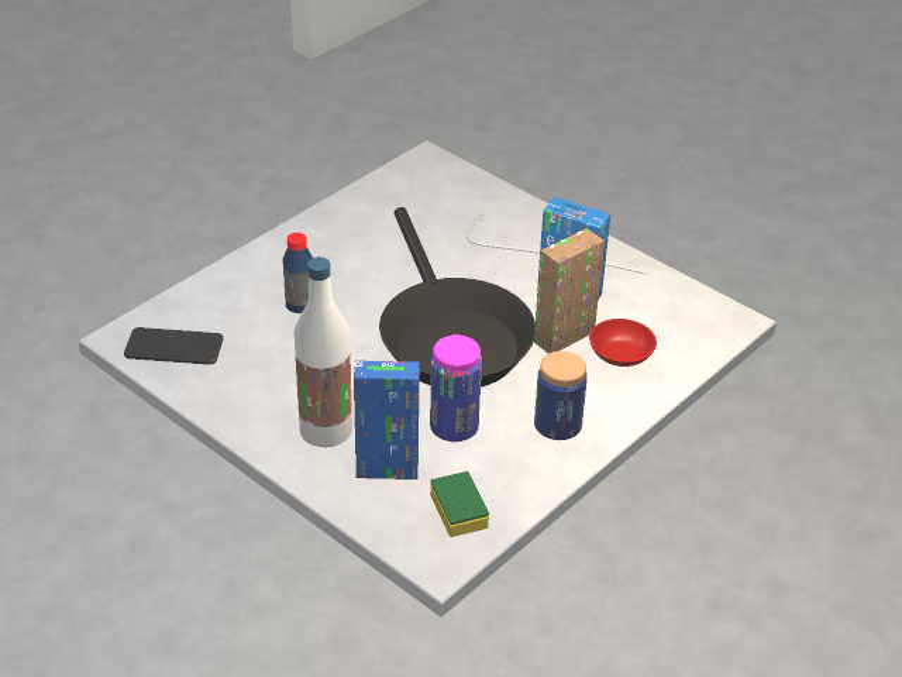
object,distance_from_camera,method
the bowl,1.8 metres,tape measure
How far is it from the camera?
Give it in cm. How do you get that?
Depth ≈ 180.0 cm (your figure)
No estimate is needed, so the answer is 180.0 cm.
